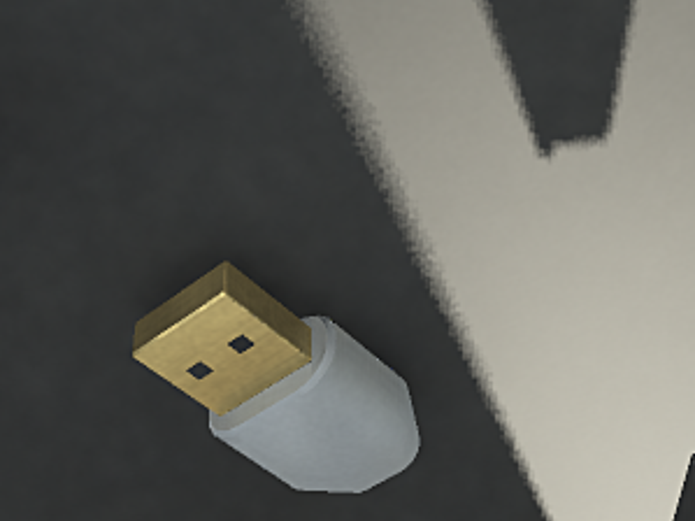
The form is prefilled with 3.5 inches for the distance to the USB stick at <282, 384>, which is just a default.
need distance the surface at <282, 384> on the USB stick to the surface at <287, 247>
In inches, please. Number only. 0.5
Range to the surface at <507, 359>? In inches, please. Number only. 4.6
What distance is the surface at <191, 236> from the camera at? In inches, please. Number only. 4.1
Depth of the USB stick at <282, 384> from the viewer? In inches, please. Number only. 4.2
